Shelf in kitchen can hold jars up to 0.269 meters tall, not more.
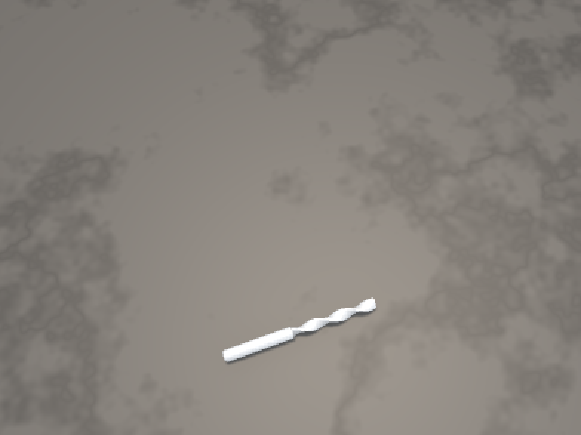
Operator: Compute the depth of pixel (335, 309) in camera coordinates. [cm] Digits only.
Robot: 20.8
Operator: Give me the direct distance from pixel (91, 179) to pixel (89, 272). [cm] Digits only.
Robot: 3.7
